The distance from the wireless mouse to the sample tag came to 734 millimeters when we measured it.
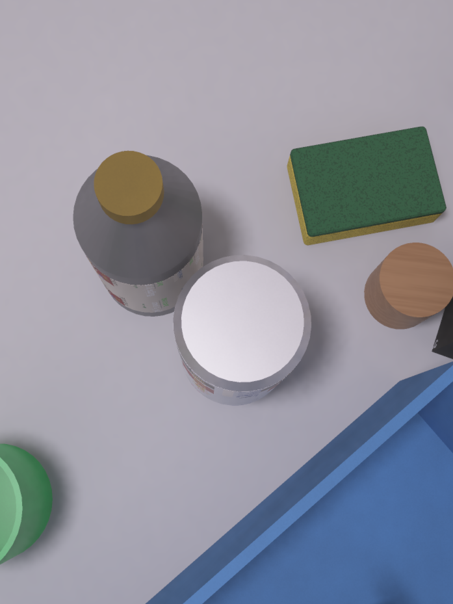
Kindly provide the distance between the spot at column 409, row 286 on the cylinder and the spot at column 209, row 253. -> around 128 millimeters
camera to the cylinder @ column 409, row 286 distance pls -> around 456 millimeters
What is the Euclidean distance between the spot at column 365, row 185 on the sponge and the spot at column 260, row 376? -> around 174 millimeters
